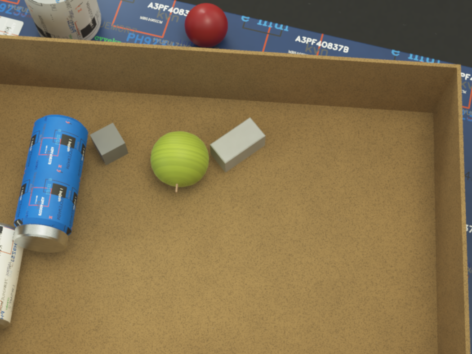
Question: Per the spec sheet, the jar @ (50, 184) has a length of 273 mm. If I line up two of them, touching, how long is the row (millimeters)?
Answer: 546 mm

